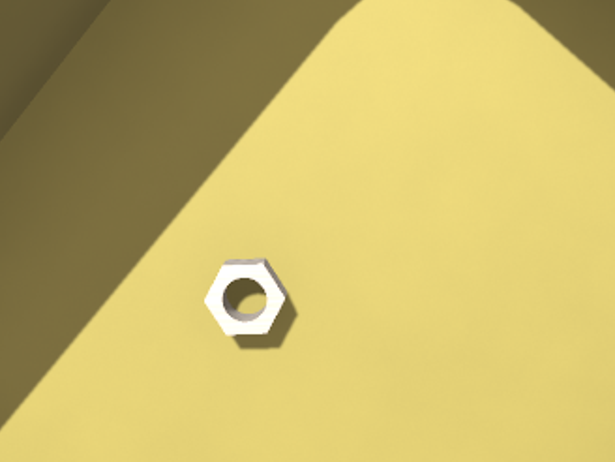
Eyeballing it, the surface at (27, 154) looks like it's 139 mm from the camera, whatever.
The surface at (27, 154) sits 286 mm from the camera.
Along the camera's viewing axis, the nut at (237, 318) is 282 mm out.
